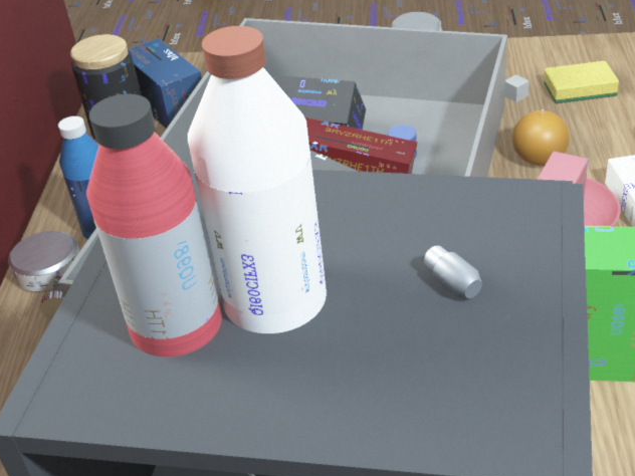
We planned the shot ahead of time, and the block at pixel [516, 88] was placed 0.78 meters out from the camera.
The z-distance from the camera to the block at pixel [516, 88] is 0.78 meters.
